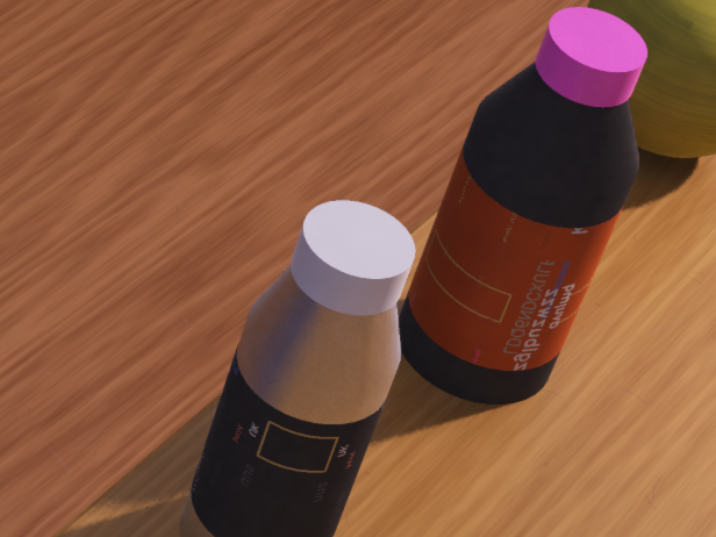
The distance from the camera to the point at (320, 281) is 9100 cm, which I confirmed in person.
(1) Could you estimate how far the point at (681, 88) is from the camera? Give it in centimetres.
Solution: 93.8 cm.
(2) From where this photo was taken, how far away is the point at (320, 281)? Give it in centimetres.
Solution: That 9100 cm doesn't fit this picture. I'd estimate 70.9 cm.
